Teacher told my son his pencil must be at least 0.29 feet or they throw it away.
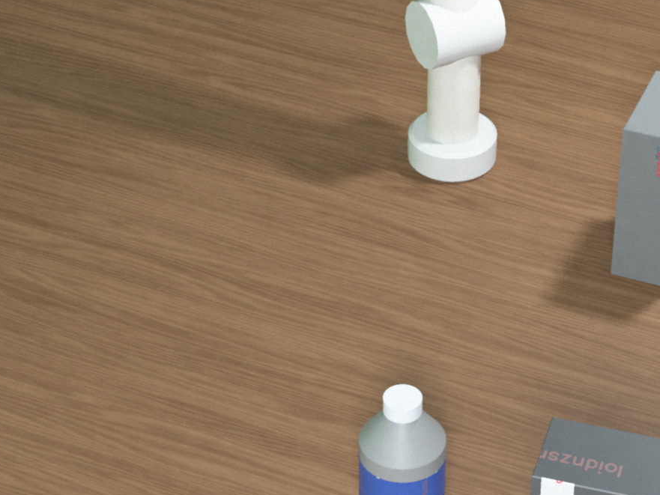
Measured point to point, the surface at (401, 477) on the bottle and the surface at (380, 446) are 0.1 feet apart.
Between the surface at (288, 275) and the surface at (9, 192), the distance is 1 foot.
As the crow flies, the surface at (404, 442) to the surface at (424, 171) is 1.7 feet.
